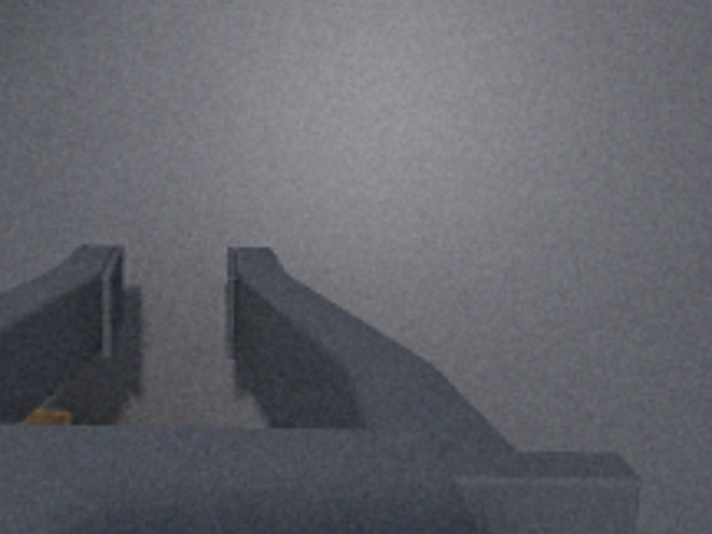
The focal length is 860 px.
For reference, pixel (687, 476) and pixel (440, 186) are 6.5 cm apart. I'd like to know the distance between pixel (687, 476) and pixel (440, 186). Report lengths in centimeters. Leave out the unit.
6.5

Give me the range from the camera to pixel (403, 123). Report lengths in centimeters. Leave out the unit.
16.6

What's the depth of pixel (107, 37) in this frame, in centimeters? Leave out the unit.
16.6

